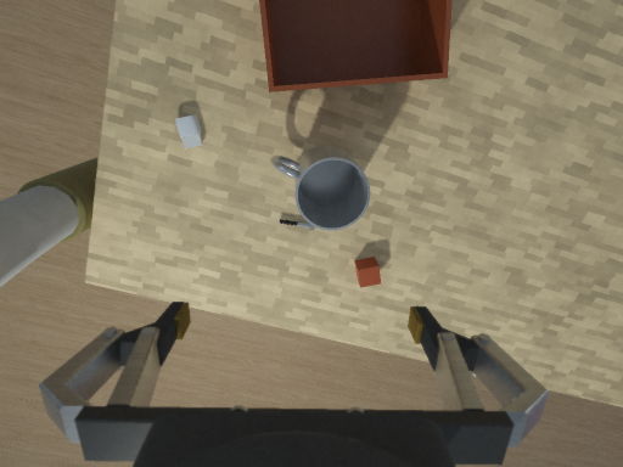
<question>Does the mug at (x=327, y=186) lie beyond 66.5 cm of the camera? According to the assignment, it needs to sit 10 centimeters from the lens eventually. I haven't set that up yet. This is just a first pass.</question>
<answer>No</answer>
